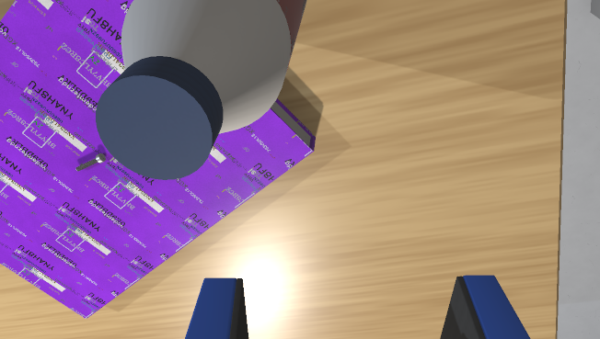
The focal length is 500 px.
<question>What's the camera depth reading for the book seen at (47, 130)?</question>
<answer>around 31 cm</answer>
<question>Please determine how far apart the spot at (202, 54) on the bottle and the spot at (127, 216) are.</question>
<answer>around 23 cm</answer>
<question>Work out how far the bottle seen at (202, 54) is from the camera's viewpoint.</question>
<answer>around 14 cm</answer>
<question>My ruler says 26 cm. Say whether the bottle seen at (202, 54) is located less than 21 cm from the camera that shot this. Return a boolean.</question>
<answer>false</answer>
